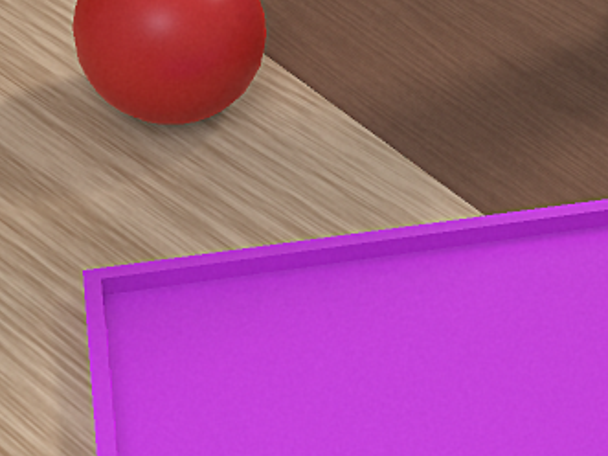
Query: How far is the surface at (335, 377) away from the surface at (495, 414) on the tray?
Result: 53 mm
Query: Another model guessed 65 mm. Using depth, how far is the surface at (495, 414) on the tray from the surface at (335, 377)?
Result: 53 mm
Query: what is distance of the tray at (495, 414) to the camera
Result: 553 mm
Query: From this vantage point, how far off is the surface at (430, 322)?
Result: 588 mm
